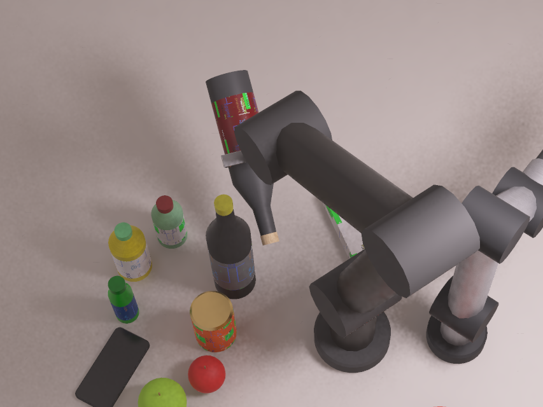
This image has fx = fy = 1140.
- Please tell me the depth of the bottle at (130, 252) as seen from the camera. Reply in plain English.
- The distance between the lens and the bottle at (130, 252) is 2 m.
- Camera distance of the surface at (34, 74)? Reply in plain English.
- Along the camera's viewing axis, the surface at (34, 74) is 2.31 m out.
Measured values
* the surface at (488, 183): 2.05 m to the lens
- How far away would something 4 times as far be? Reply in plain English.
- It works out to 8.2 m.
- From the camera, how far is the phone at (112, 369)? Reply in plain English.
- The z-distance from the camera to the phone at (112, 369) is 1.9 m.
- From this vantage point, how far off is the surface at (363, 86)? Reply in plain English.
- In camera coordinates, the surface at (363, 86) has a depth of 2.16 m.
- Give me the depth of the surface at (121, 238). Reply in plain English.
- The z-distance from the camera to the surface at (121, 238) is 1.87 m.
